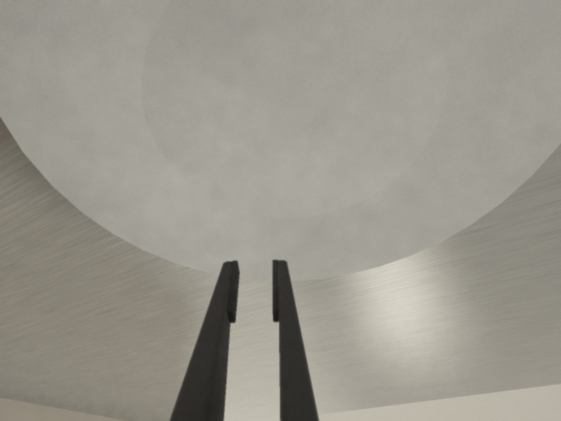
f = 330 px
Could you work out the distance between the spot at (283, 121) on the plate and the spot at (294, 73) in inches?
Roughly 1 inch
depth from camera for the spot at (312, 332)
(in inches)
Roughly 15.3 inches
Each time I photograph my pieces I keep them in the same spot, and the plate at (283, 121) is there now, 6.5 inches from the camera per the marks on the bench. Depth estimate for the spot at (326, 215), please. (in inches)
Roughly 8.7 inches
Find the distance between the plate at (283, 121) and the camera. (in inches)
6.5 inches
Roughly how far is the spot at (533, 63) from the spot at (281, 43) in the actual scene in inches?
Roughly 4.1 inches
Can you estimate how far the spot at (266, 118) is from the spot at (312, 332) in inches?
Roughly 11.8 inches
